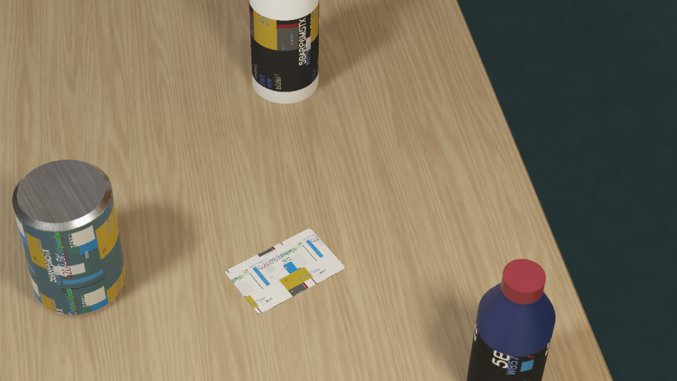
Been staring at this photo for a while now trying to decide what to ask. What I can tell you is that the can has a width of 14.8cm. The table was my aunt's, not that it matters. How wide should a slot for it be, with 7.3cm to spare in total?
22.1cm
